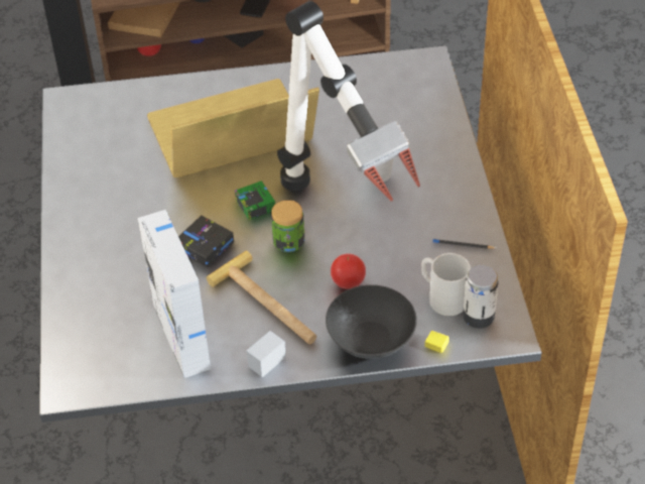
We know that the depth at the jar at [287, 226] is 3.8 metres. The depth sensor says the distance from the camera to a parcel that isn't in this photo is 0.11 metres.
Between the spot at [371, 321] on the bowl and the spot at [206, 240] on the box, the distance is 0.54 metres.
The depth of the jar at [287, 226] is 3.8 metres.
